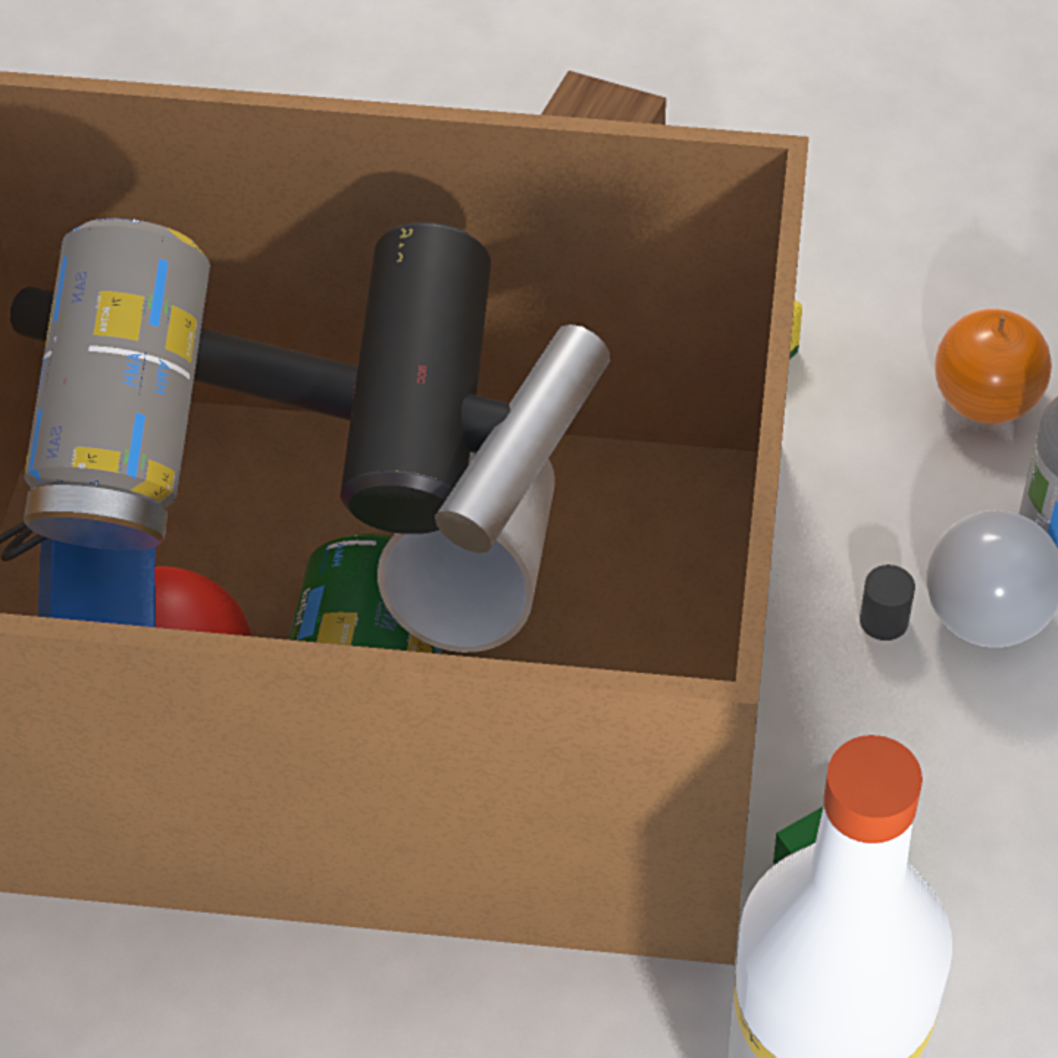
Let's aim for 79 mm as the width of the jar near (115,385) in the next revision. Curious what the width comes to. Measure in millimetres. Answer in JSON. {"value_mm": 61}
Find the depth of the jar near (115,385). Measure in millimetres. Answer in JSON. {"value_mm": 893}
